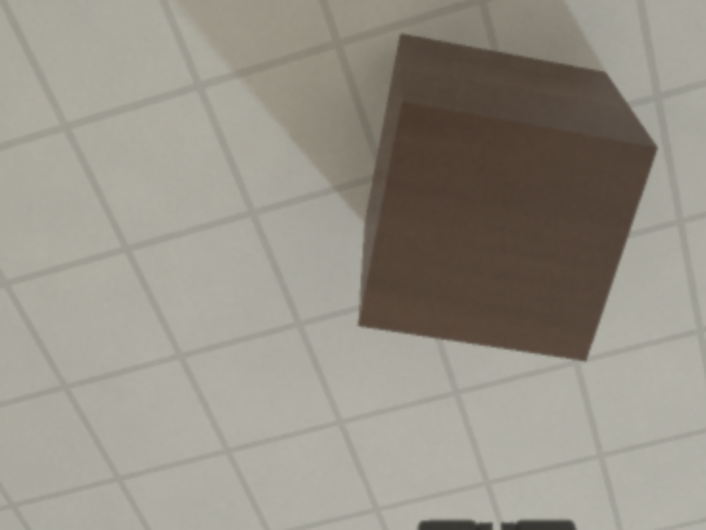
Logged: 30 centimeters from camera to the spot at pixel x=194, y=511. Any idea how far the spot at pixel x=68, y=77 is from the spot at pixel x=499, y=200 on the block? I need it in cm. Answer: 11.4 centimeters
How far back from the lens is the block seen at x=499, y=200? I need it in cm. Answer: 18.9 centimeters
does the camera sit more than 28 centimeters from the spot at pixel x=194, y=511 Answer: Yes
